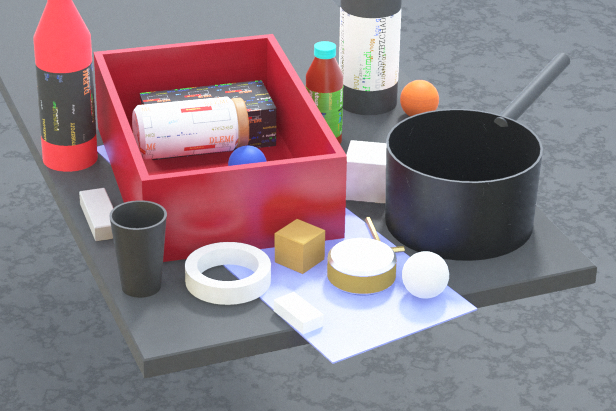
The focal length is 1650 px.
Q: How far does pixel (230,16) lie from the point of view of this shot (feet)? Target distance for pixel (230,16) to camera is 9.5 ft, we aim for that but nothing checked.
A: 9 ft
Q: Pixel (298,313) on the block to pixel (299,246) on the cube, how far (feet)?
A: 0.4 ft
